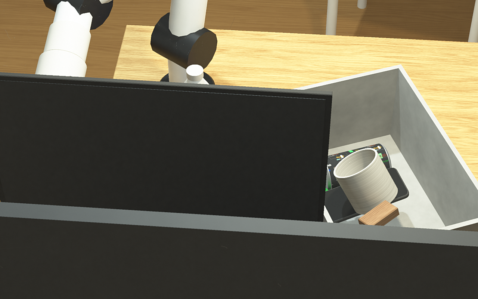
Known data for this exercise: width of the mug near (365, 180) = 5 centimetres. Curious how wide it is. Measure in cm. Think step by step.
Actual span ~ 5.0 cm, as given
Answer: 5.0 cm
